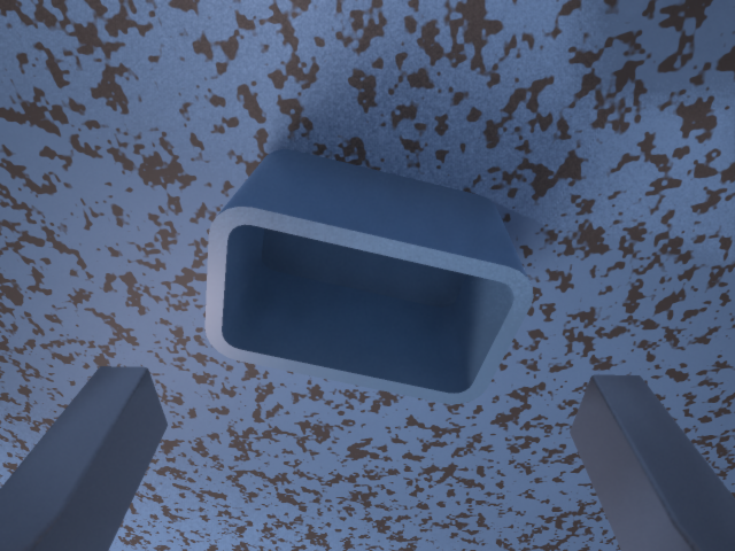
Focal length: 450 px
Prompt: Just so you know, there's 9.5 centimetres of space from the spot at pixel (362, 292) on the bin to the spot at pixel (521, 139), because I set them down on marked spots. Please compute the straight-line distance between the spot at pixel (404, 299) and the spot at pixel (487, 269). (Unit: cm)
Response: 7.8

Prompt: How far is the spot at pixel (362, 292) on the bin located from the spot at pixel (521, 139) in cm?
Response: 9.5

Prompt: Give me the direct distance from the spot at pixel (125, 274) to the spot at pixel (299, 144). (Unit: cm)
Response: 11.3

